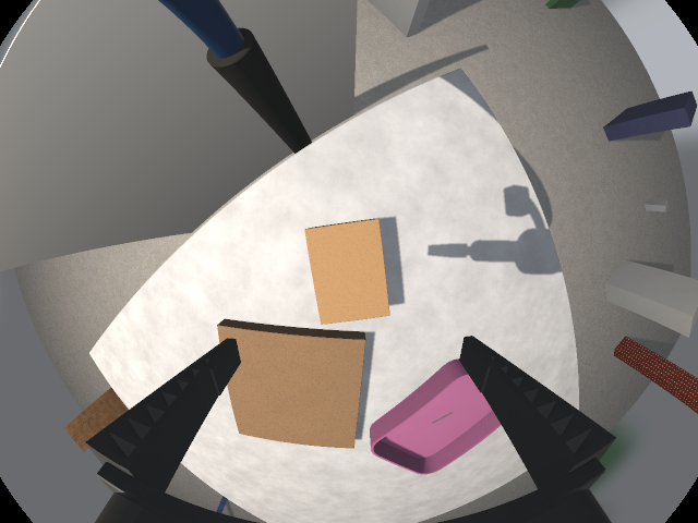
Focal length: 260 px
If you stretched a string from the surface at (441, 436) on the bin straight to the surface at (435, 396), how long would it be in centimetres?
18.2cm.

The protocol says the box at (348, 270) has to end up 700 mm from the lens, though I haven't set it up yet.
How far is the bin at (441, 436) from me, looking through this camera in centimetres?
43.1cm.

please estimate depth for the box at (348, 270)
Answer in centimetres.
32cm.

